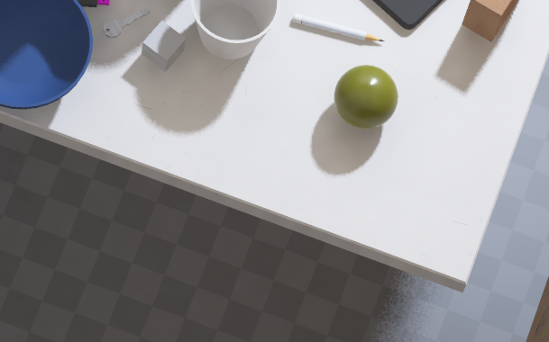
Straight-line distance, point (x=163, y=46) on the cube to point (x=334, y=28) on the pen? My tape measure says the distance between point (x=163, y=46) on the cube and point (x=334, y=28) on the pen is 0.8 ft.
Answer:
0.8 ft.
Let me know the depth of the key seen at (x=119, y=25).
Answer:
About 15.1 ft.
